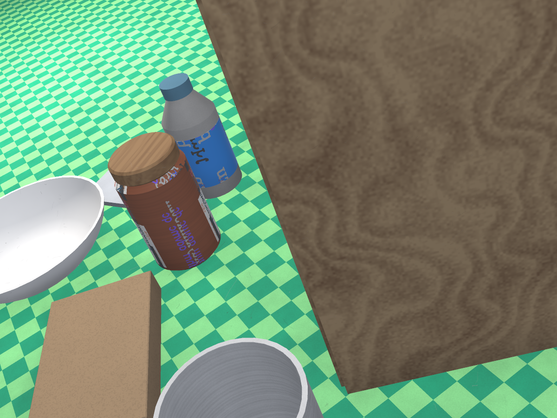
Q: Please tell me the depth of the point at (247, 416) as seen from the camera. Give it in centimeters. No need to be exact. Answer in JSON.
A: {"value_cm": 40}
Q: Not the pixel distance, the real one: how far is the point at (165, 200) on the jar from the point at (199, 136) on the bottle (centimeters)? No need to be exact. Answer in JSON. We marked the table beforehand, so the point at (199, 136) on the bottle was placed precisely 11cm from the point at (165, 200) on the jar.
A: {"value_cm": 11}
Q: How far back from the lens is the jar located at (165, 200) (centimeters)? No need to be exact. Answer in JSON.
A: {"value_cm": 56}
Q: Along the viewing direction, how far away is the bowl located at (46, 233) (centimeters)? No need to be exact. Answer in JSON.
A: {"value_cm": 72}
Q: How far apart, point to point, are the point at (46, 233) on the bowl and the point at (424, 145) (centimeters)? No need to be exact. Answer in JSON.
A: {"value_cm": 51}
